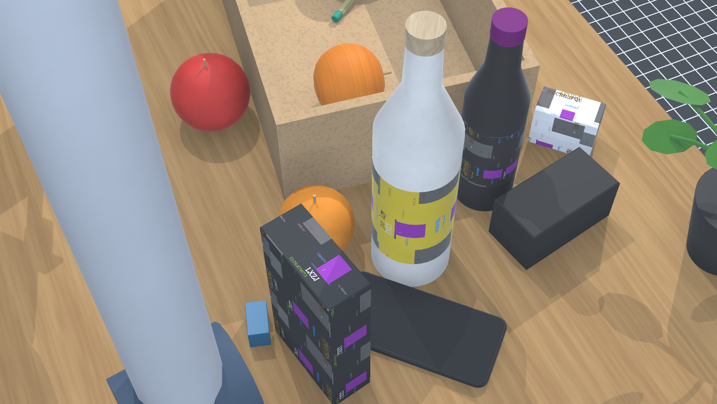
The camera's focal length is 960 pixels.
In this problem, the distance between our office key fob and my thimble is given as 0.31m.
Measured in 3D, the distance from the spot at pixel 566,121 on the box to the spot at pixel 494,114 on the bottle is 0.151m.
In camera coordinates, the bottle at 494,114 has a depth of 0.852m.
